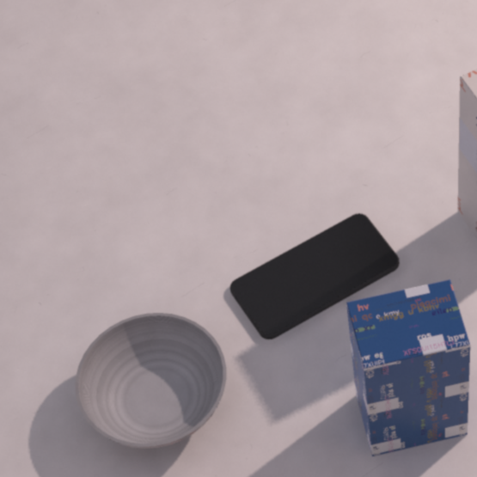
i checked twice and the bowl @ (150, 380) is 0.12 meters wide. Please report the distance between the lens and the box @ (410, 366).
Roughly 1.1 meters
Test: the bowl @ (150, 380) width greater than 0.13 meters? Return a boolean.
False
